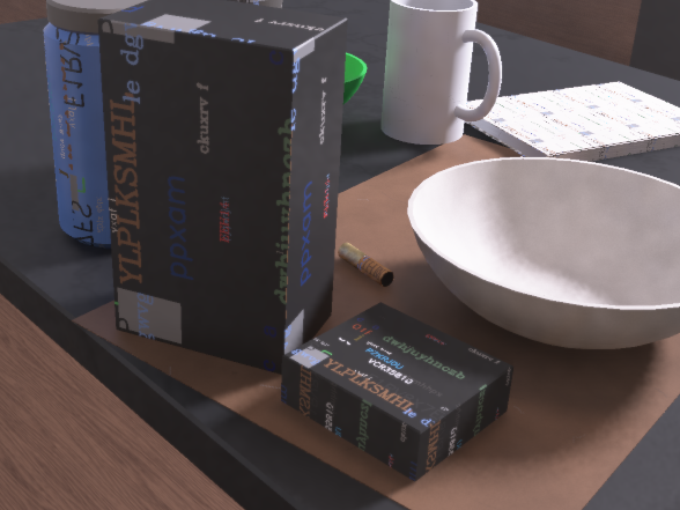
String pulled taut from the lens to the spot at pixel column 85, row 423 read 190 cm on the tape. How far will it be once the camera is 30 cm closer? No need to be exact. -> 160 cm
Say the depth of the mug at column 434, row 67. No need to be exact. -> 79 cm
